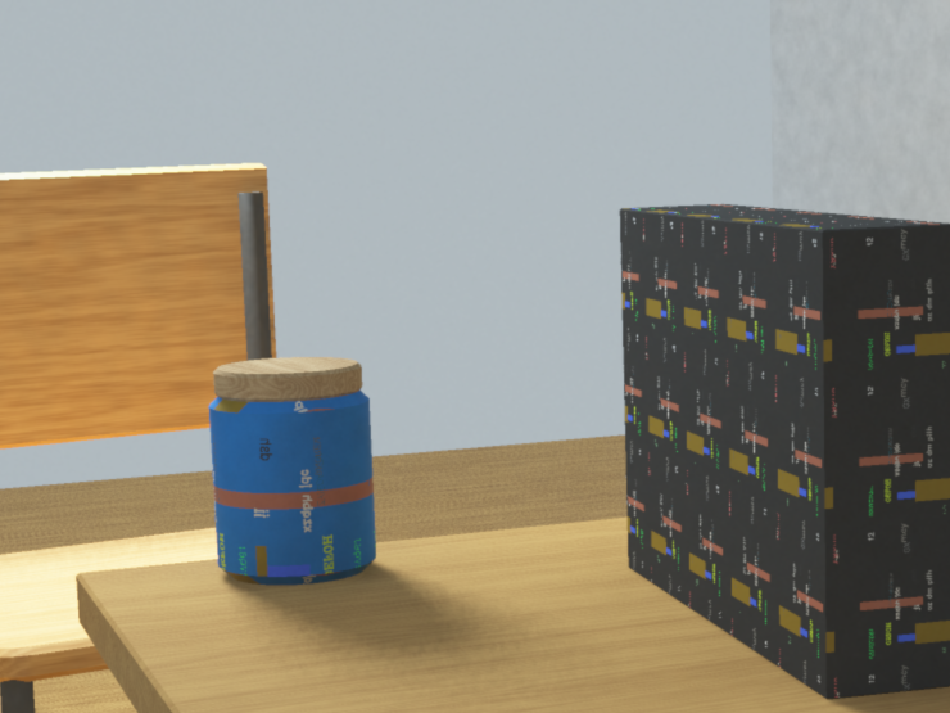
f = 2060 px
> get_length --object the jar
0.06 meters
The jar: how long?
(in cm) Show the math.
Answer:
Physical span ≈ 6.0 cm (given)
Answer: 6.0 cm
